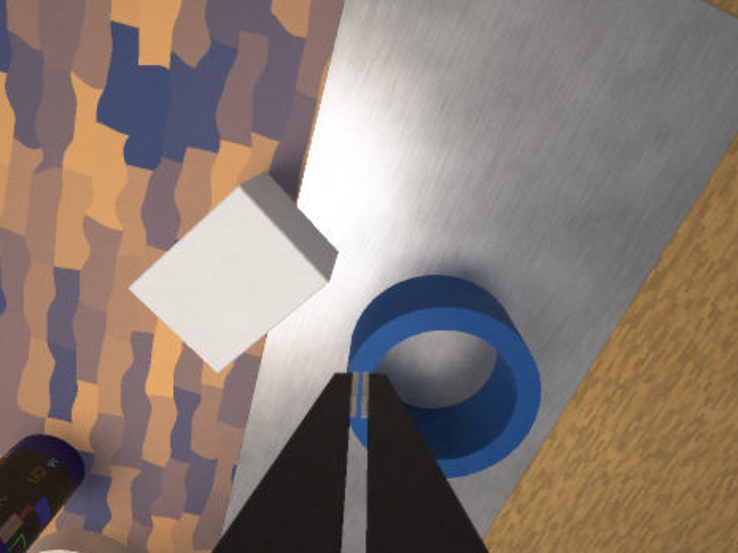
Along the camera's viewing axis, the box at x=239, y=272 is 232 millimeters out.
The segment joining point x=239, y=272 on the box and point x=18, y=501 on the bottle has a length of 192 millimeters.
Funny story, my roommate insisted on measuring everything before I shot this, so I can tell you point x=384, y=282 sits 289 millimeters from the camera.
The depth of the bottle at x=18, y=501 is 284 millimeters.
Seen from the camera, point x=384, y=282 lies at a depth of 289 millimeters.
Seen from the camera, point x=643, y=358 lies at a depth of 1227 millimeters.
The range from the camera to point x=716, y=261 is 1143 millimeters.
